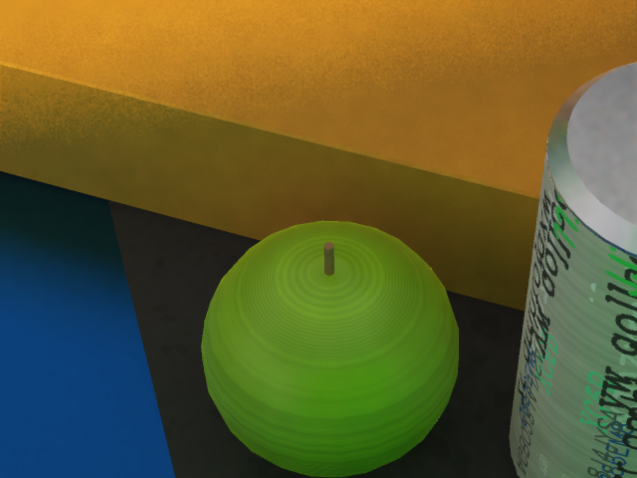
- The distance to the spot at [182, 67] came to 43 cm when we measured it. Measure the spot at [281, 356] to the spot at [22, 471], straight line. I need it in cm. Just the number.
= 8.3
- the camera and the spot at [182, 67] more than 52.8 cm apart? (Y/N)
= N
